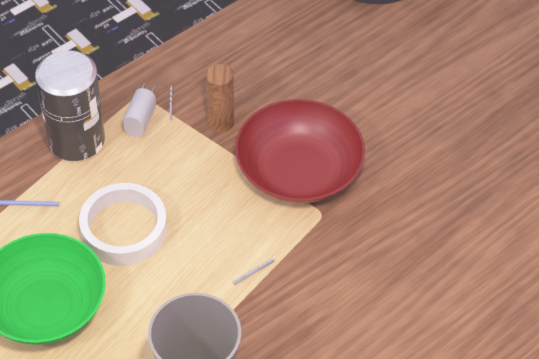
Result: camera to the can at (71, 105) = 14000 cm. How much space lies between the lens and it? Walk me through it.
14000 cm can't be right, so I'll go by the picture.
Real span: about 6.4 cm
Endpoints: (42, 110), (99, 101)
Apparent span = sqrt((99 - 42)^2 + (110 - 101)^2) = 58 px
Focal length: about 1350 px
Distance from the camera = focal length * real span / apparent span = 1350 * 6.4 / 58 = 149.0 cm
